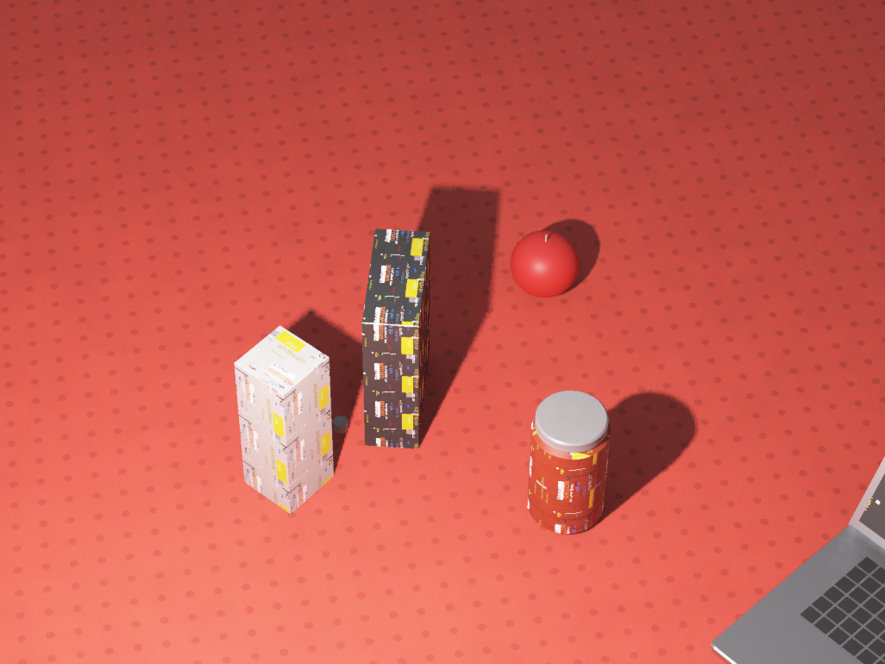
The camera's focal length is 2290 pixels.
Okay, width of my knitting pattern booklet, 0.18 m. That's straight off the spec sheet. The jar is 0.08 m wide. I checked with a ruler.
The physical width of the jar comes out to 0.08 m.
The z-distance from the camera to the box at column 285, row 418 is 2.36 m.
